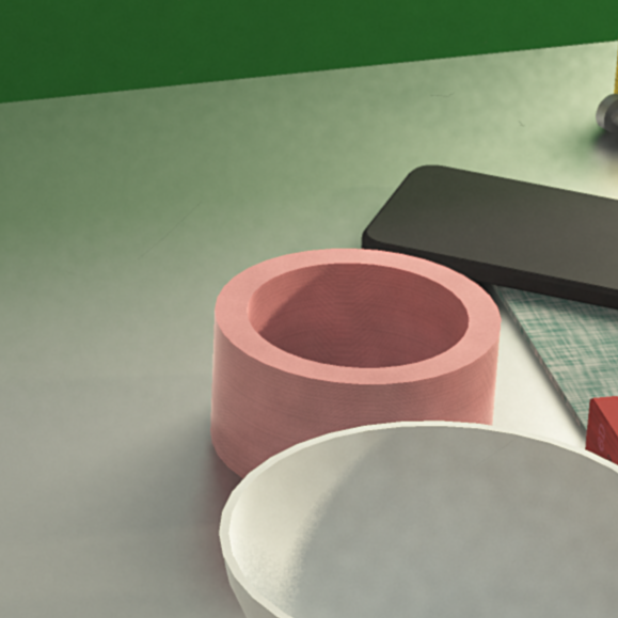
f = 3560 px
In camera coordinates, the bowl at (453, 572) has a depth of 115cm.
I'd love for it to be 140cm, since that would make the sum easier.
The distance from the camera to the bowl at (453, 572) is 115cm.
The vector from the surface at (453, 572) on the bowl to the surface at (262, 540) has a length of 7cm.
